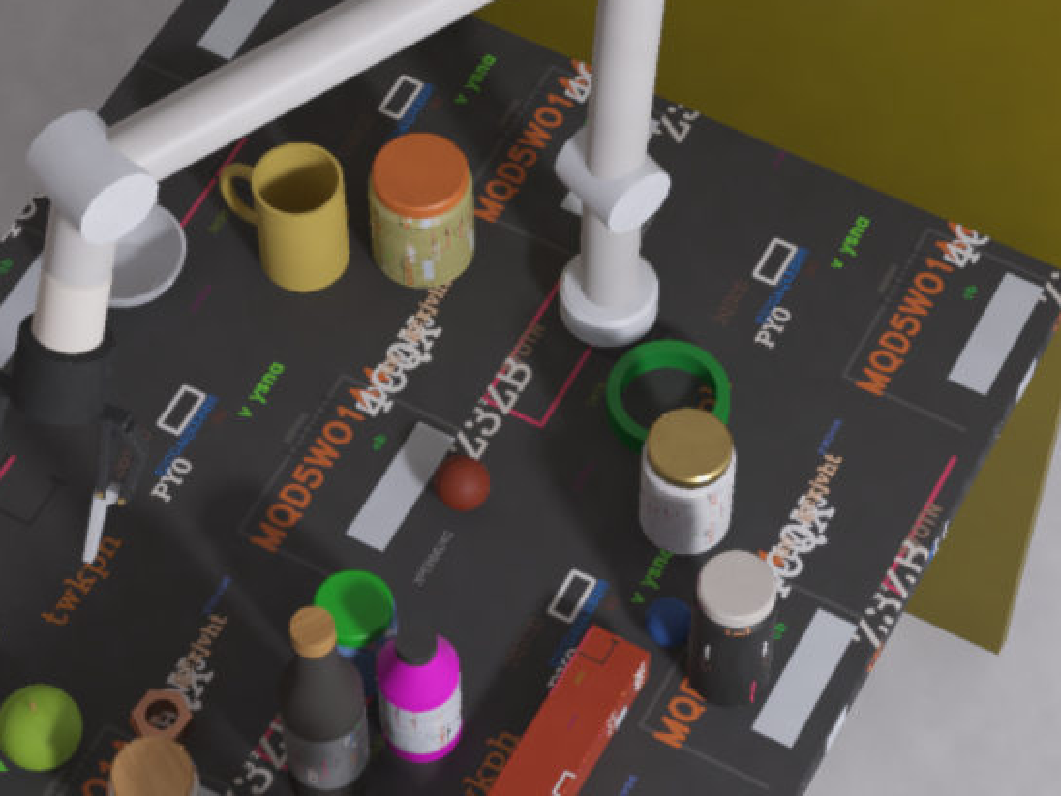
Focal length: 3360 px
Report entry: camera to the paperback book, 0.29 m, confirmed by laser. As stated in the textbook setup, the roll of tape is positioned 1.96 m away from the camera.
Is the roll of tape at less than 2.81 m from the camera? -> Yes
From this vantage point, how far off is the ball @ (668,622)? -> 1.85 m
